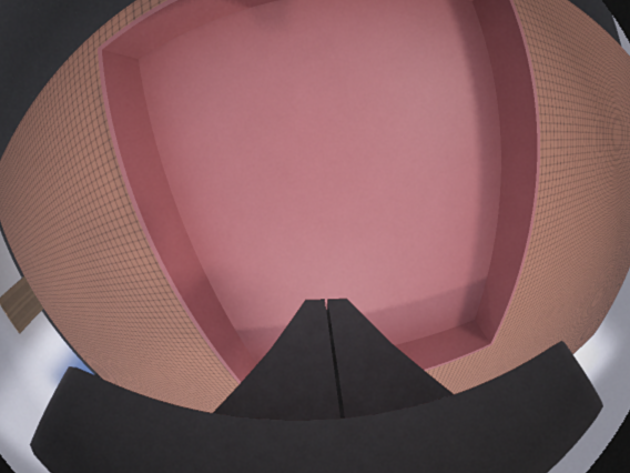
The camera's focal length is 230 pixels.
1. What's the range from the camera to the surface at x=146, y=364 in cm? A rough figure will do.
26
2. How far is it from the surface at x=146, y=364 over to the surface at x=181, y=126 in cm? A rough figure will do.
35
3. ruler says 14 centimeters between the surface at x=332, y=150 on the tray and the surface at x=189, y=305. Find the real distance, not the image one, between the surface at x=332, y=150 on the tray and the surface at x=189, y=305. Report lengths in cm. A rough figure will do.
14
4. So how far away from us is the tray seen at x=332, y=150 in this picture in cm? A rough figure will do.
14
